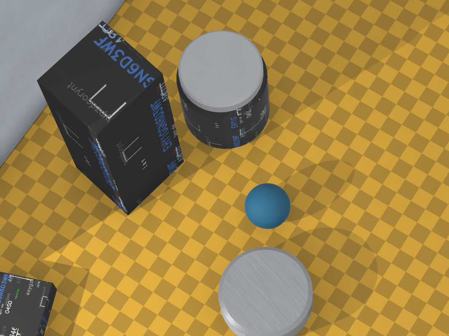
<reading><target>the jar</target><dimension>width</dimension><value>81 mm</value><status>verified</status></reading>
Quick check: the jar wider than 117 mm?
no
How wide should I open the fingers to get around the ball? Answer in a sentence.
The physical width of the ball comes out to 41 mm.
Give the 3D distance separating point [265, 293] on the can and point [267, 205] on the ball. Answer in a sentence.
A string stretched from point [265, 293] on the can to point [267, 205] on the ball would measure 81 mm.
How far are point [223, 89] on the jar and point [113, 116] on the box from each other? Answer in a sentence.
The Euclidean distance from point [223, 89] on the jar to point [113, 116] on the box measures 148 mm.
